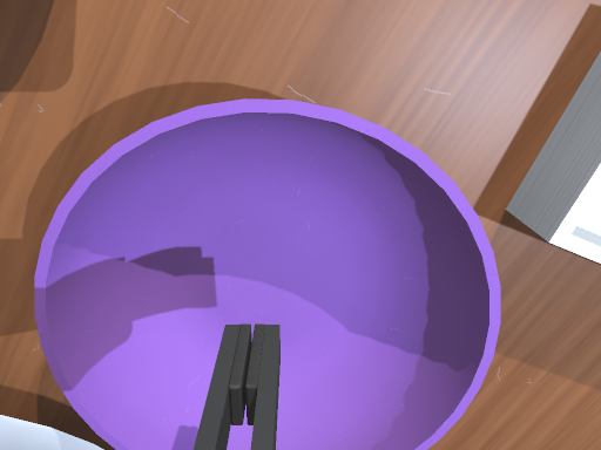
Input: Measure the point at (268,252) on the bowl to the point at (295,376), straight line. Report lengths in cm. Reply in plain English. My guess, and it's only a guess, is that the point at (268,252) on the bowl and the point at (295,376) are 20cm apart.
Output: I get 5cm.
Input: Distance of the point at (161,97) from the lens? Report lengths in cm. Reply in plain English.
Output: Close to 14.1cm.
